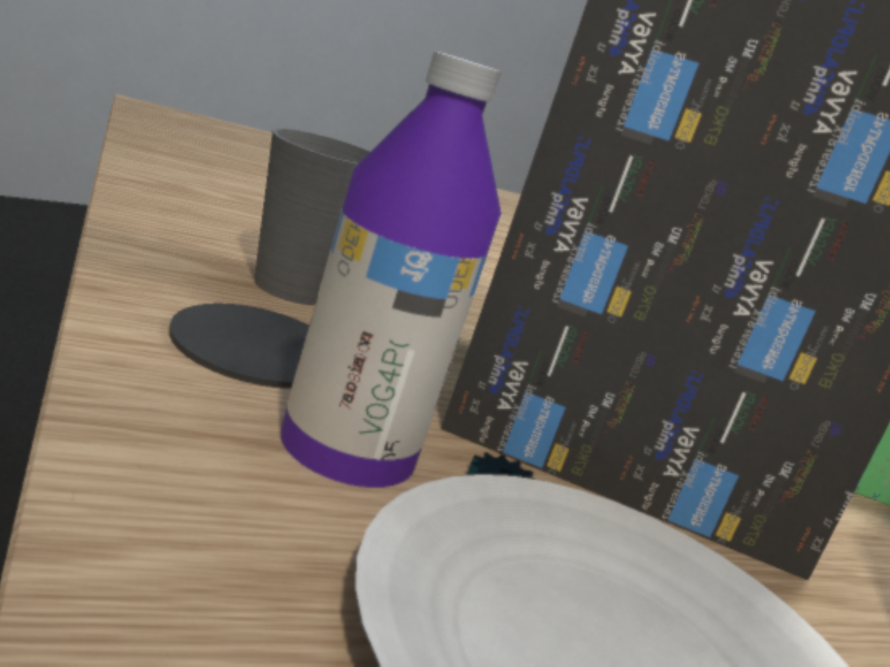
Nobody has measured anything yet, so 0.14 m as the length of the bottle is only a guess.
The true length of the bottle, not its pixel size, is 0.19 m.
